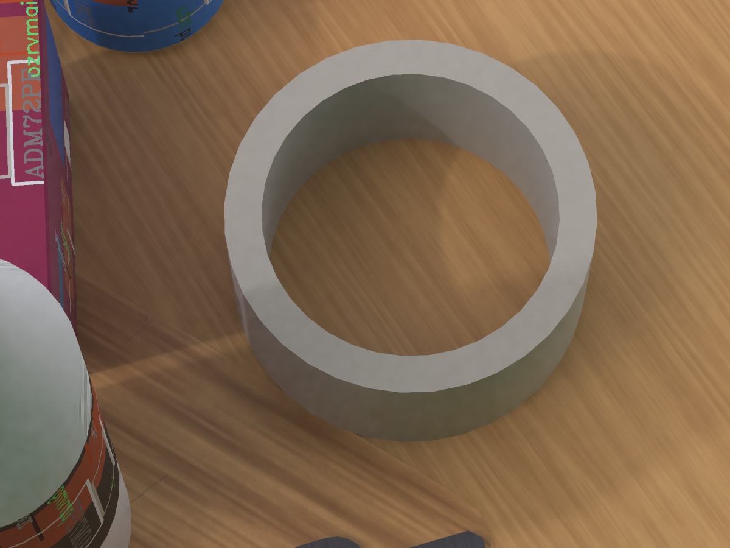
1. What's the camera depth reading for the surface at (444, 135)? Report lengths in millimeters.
about 848 mm
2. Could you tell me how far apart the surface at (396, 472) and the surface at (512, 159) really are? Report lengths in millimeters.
about 89 mm
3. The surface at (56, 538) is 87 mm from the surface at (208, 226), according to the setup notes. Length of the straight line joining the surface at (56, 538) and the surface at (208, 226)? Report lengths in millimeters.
87 mm
